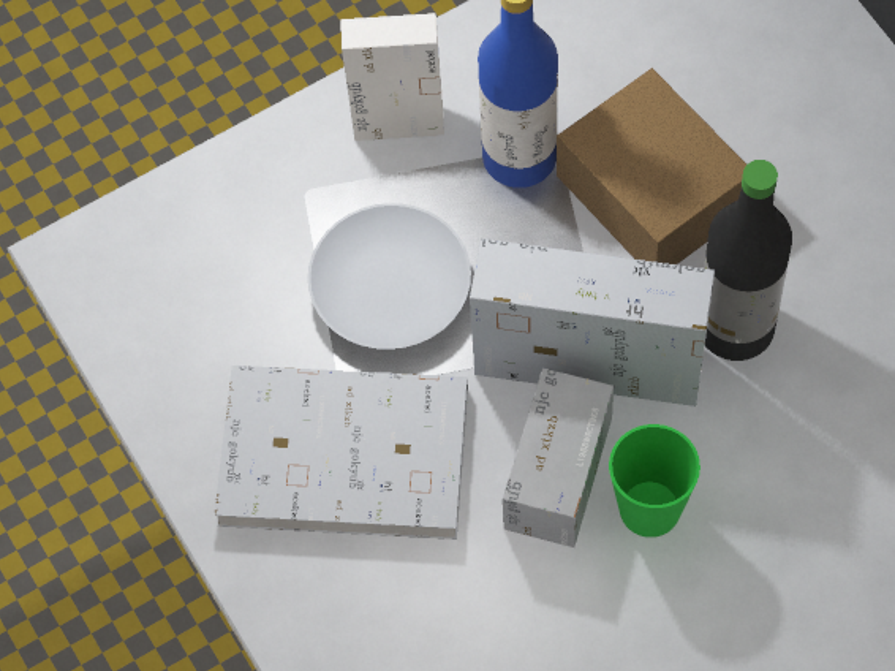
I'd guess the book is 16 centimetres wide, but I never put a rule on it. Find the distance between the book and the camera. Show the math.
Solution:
Physical size ≈ 16.0 cm
Edges: (336, 532), (345, 371)
Apparent size = √((345 − 336)² + (532 − 371)²) = 161 px
Focal length ≈ 2450 px
Distance = focal length × physical size / apparent size = 2450 × 16.0 / 161 = 243.5 cm
